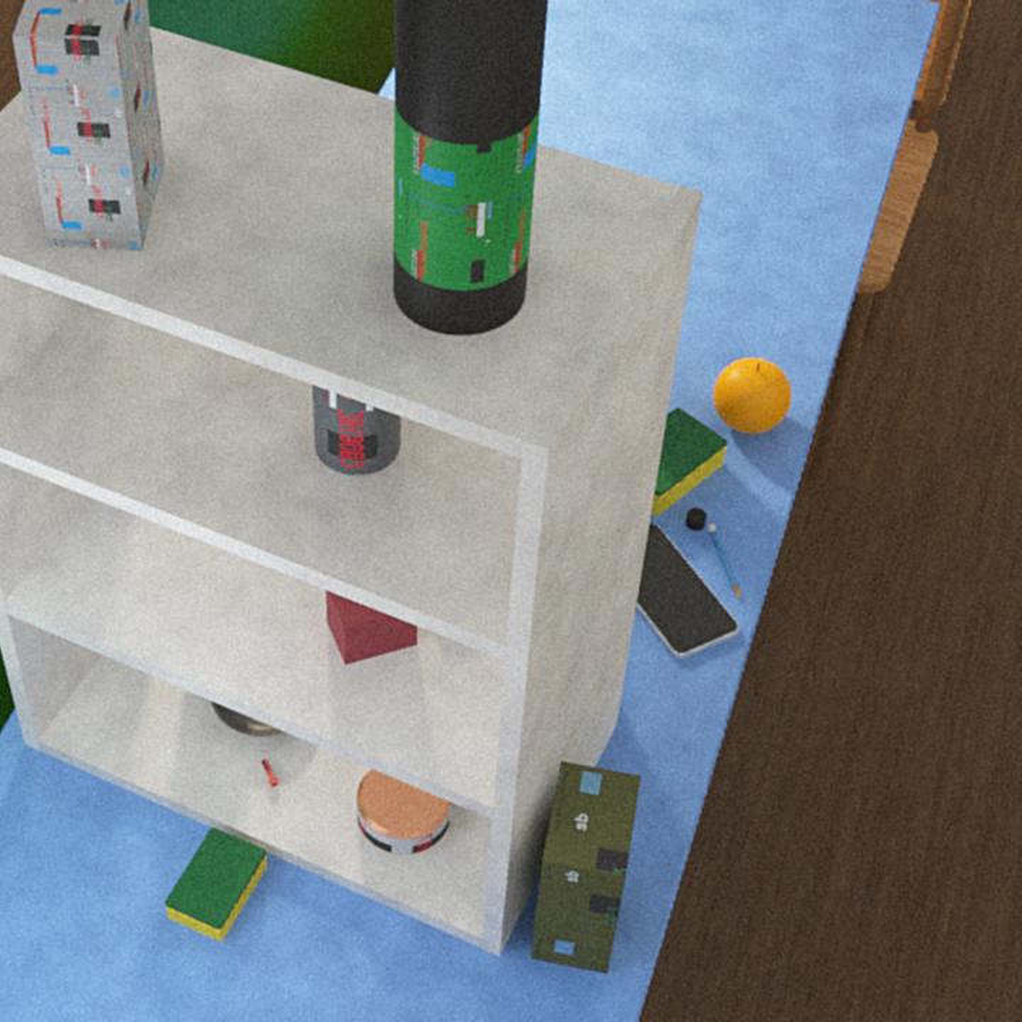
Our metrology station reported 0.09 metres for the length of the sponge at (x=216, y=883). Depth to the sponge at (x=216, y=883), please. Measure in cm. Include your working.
Actual size = 9.0 cm (as stated)
Endpoints: (190, 927), (242, 839)
Apparent size = √((242 - 190)² + (927 - 839)²) = 102 px
Focal length ≈ 1920 px
Depth = focal length × actual size / apparent size = 1920 × 9.0 / 102 = 169.4 cm
